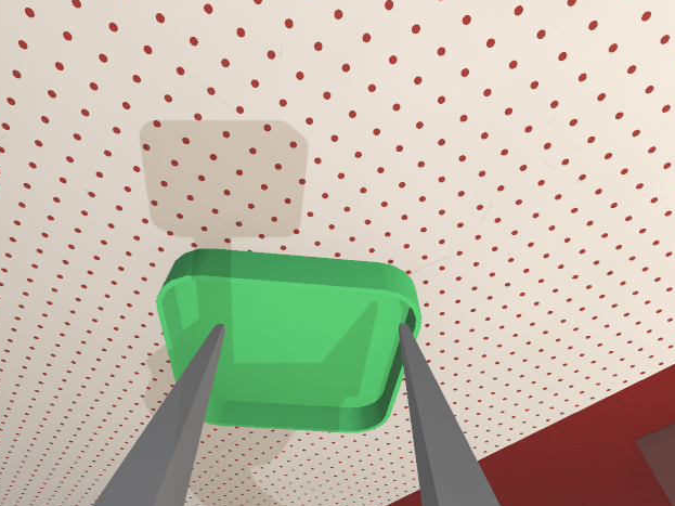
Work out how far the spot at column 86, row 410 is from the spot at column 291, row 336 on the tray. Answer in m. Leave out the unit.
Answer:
0.16
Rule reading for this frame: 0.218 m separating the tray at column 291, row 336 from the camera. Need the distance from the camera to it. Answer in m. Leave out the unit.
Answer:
0.218
